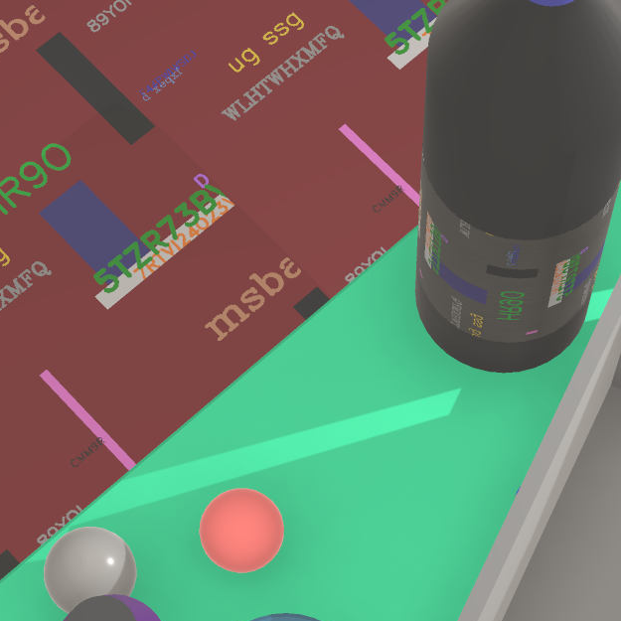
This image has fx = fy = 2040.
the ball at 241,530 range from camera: 94.3 centimetres
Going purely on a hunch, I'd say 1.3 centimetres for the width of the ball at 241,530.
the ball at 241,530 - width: 3.9 centimetres
